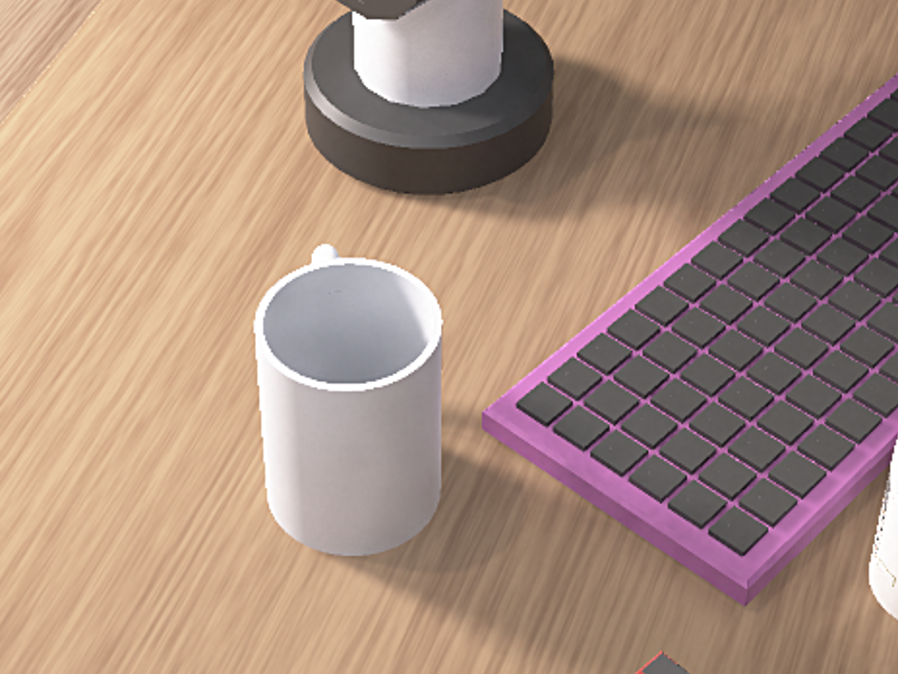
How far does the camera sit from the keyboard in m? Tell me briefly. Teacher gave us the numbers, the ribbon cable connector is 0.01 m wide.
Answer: Estimated at 0.87 m.
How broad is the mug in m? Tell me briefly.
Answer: Somewhere near 0.07 m.
